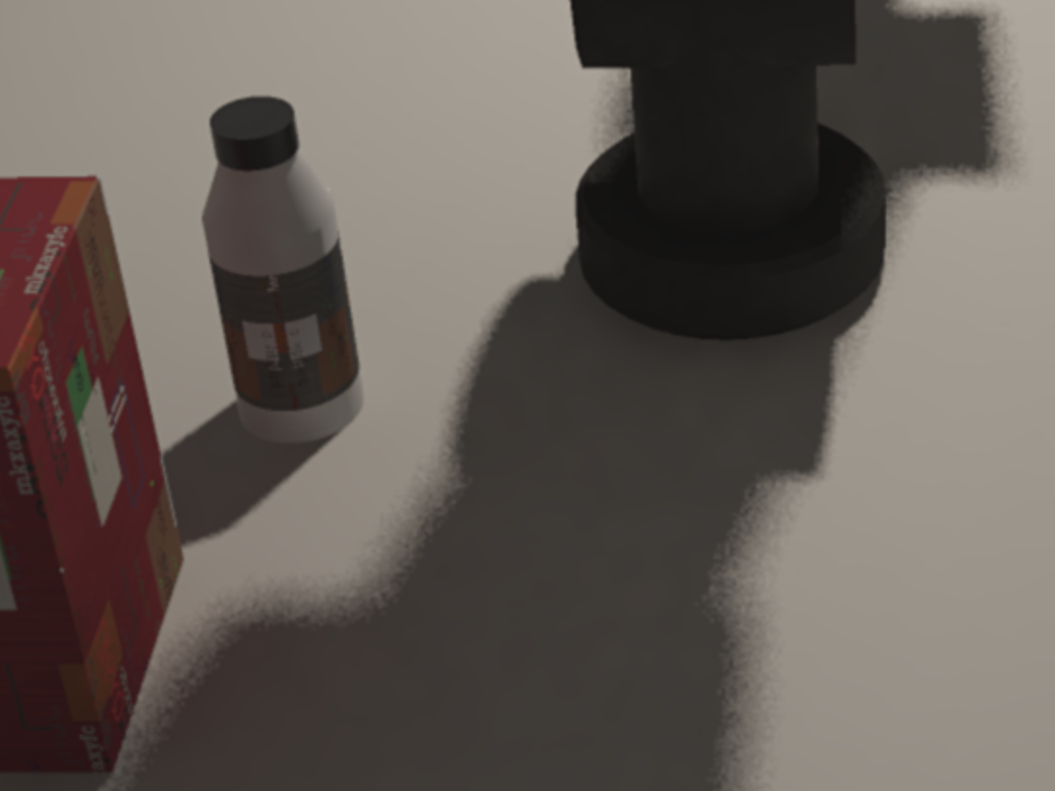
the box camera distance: 713 mm.
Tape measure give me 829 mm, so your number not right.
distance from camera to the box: 829 mm.
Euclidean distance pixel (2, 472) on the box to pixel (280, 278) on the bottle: 212 mm.
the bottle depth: 1020 mm.
